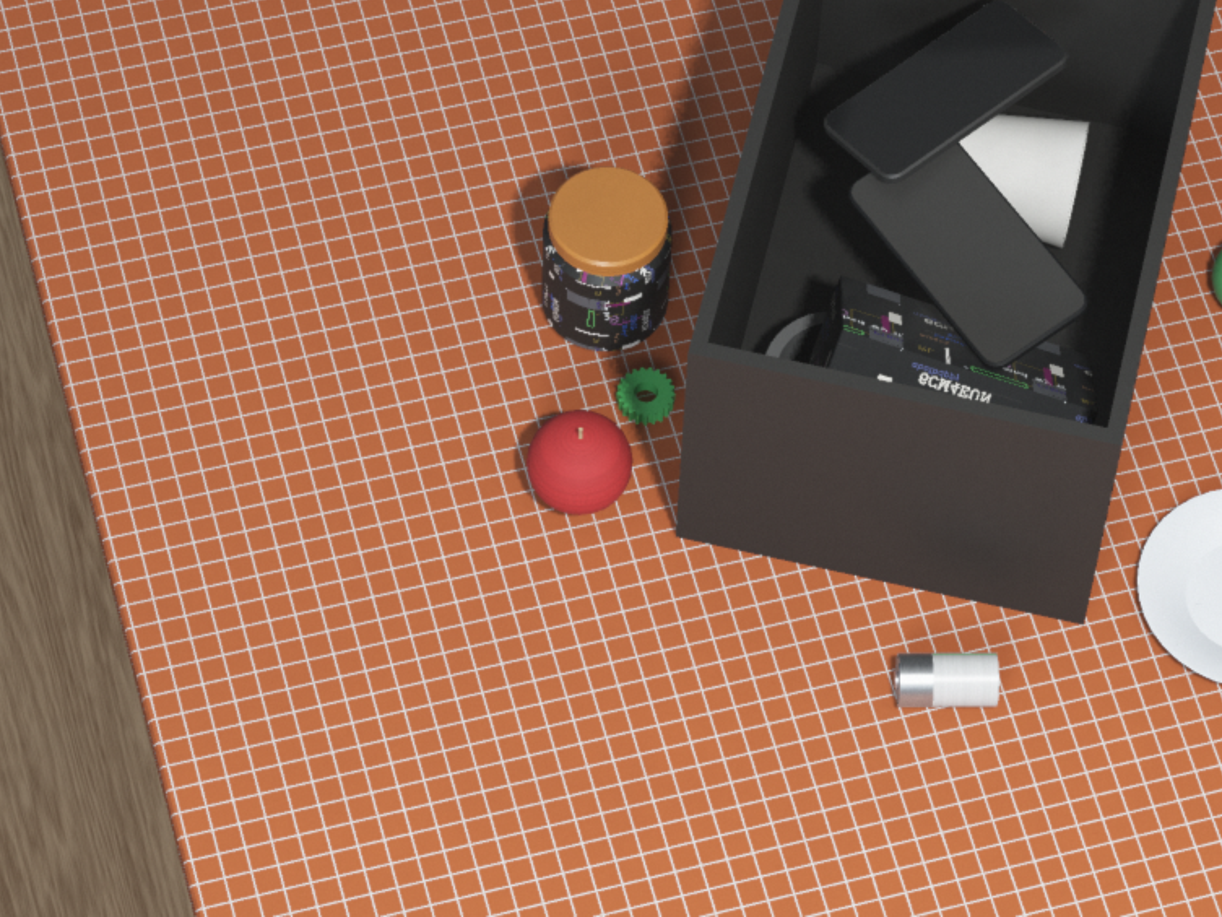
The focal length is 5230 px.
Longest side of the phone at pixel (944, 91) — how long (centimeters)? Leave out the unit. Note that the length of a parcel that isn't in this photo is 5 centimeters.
15
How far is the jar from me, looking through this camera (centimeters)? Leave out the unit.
324
